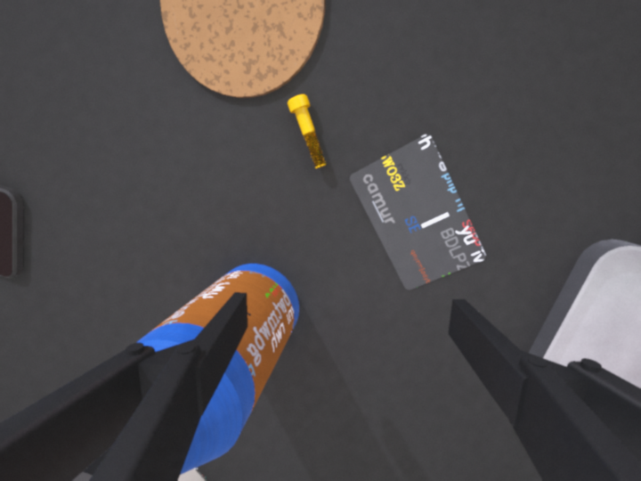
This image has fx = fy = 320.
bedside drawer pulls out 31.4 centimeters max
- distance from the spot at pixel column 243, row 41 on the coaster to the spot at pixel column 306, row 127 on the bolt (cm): 6.4
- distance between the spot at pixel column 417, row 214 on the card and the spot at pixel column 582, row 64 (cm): 11.3
